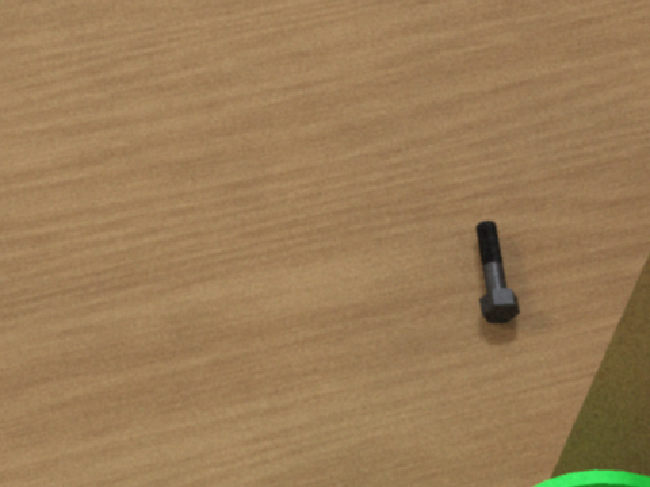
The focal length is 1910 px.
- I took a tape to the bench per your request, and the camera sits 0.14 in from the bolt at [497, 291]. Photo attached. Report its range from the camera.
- 0.14 in can't be right. It looks like about 20.4 in.
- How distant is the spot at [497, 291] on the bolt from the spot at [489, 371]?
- 0.9 in.
